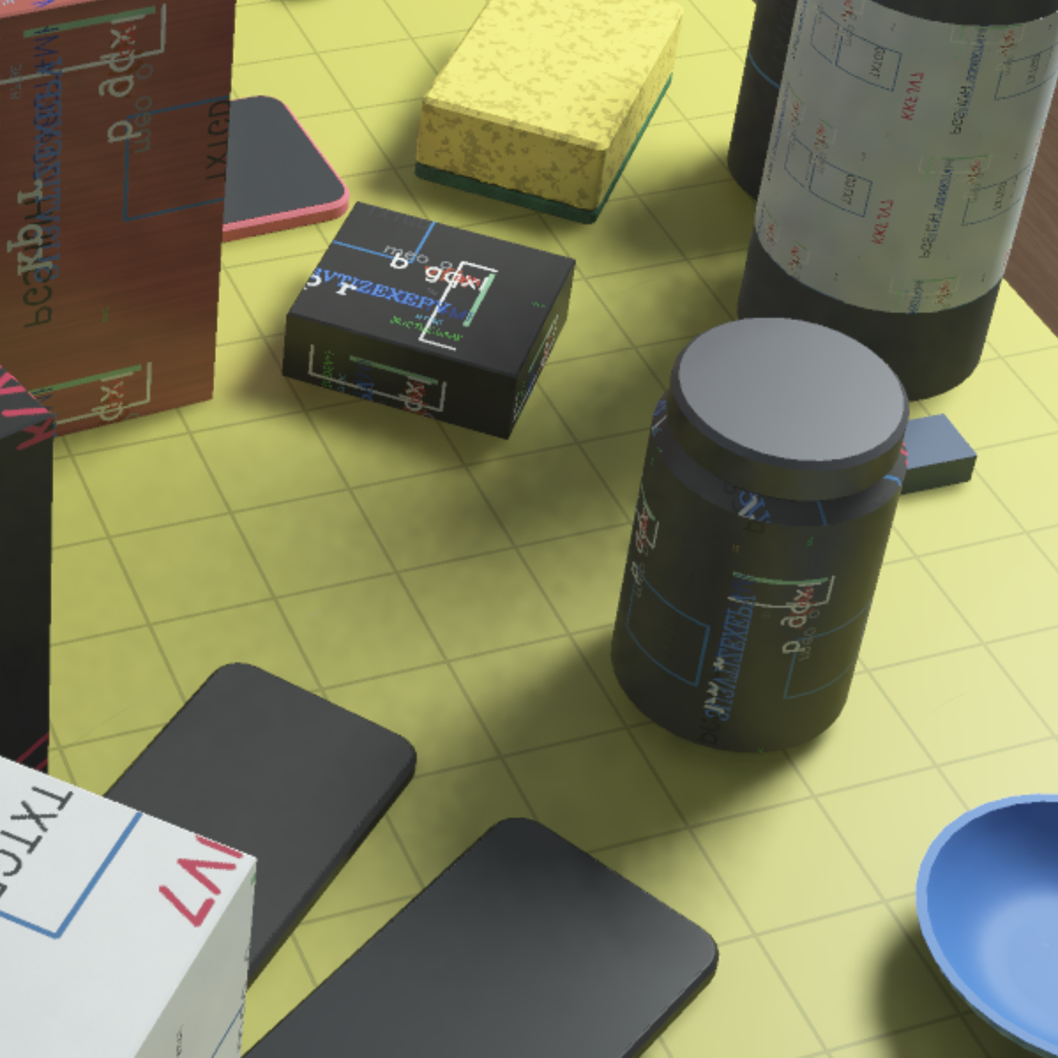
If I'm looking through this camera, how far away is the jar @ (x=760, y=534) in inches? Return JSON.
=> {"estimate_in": 31.4}
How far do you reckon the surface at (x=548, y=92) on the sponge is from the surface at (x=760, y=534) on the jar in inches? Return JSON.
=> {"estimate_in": 12.2}
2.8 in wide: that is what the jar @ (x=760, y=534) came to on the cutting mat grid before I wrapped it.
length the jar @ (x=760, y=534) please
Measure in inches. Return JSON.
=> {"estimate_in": 5.1}
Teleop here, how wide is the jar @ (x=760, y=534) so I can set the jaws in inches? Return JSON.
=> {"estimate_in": 2.8}
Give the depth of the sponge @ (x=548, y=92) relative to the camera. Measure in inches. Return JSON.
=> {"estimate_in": 42.3}
